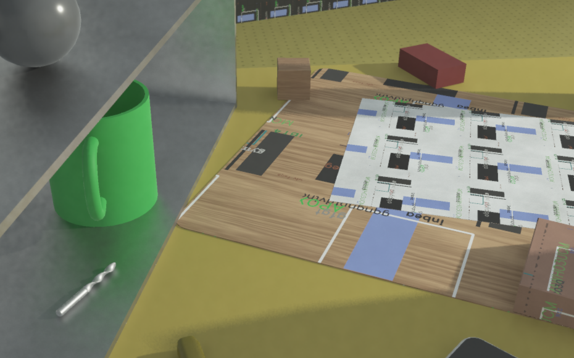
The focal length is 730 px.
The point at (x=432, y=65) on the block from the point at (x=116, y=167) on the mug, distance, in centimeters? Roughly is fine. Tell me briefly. Somewhere around 41 cm.
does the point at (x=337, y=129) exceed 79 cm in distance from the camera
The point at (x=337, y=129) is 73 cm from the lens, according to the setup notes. no
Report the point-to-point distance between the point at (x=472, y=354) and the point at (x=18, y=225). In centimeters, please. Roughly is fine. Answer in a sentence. It comes to 35 cm.
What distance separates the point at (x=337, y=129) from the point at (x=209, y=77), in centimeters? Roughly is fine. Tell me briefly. 14 cm
